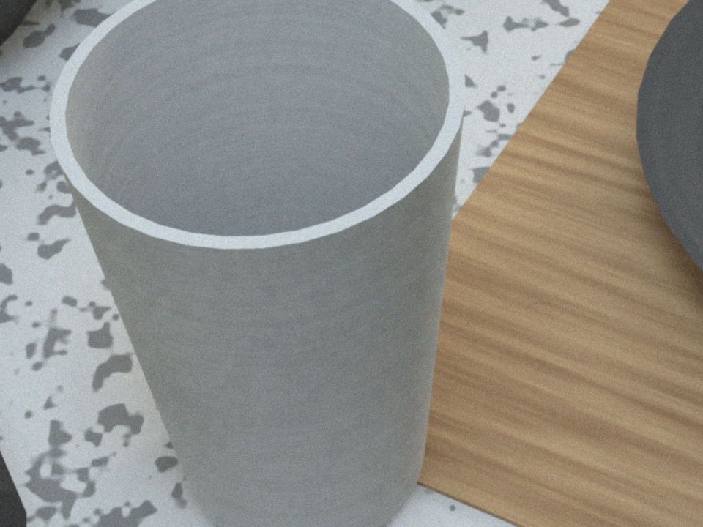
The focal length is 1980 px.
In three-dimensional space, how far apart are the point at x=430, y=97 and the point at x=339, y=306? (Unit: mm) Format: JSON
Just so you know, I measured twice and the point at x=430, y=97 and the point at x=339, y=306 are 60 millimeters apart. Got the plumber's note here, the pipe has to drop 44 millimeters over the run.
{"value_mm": 60}
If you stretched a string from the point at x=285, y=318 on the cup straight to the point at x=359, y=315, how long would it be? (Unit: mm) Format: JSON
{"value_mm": 18}
